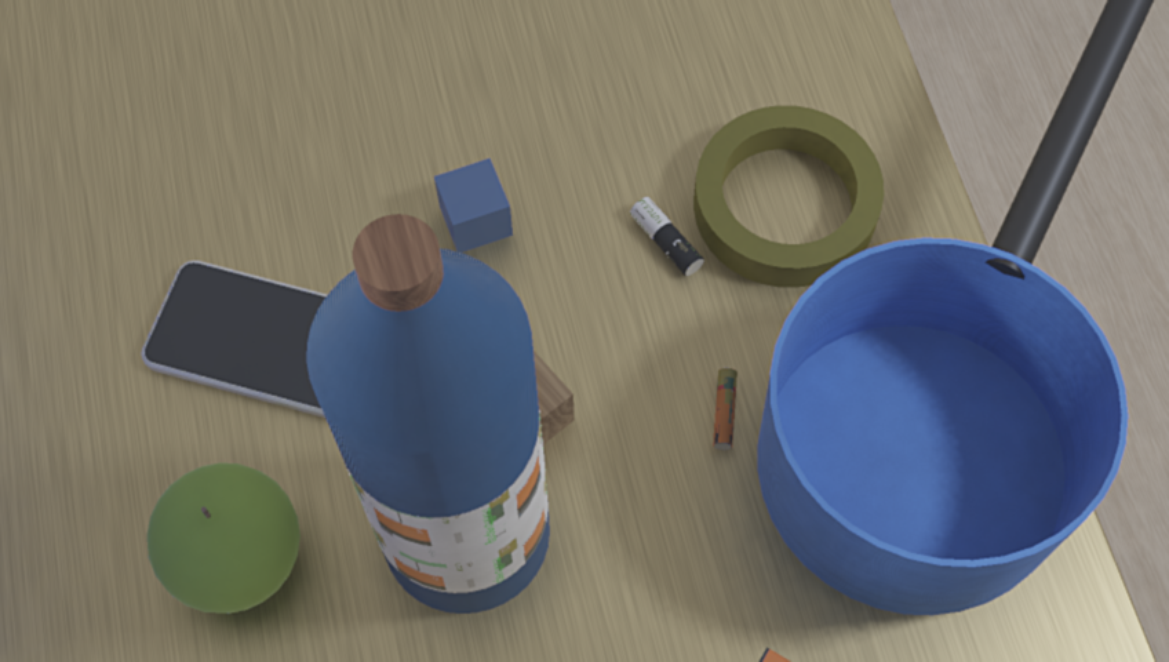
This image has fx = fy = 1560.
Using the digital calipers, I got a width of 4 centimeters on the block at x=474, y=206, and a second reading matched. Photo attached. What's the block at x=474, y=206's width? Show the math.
Real size = 4.0 cm (from the question)
So the width is 4.0 cm.
